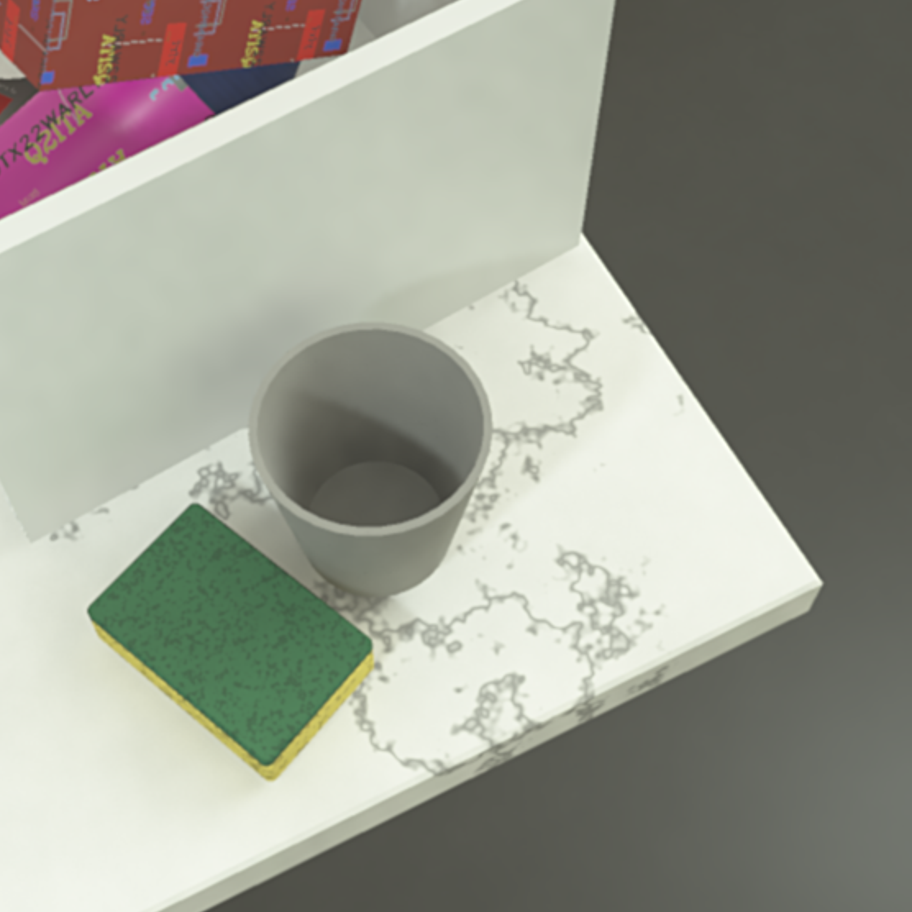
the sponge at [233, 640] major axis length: 9.2 centimetres
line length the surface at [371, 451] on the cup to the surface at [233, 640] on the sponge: 9.7 centimetres
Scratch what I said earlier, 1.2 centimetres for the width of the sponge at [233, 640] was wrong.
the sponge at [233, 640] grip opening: 6 centimetres
